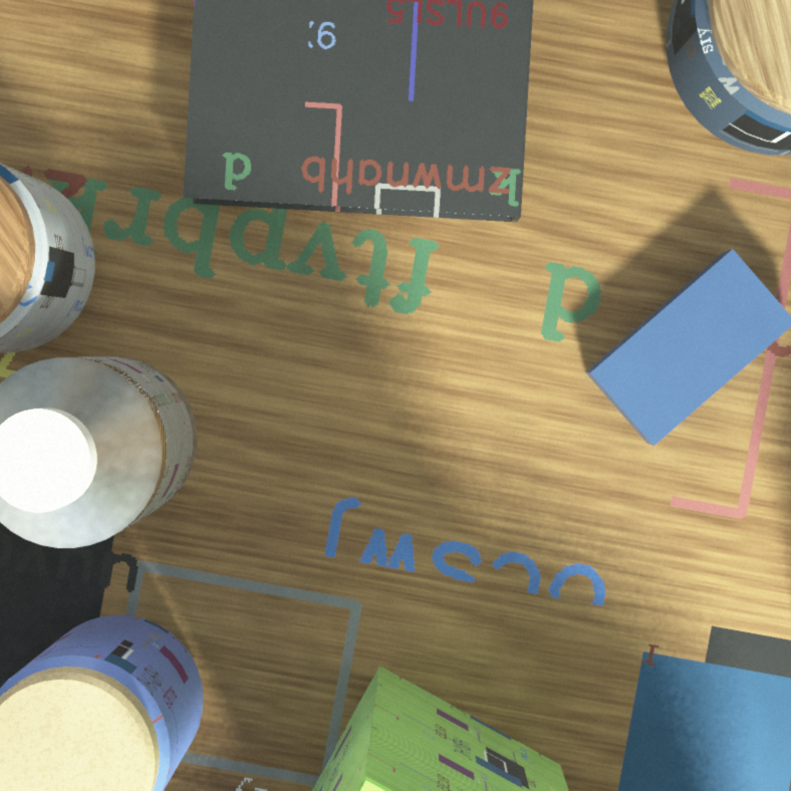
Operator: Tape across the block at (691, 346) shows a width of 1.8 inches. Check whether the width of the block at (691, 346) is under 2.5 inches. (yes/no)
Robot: Yes.
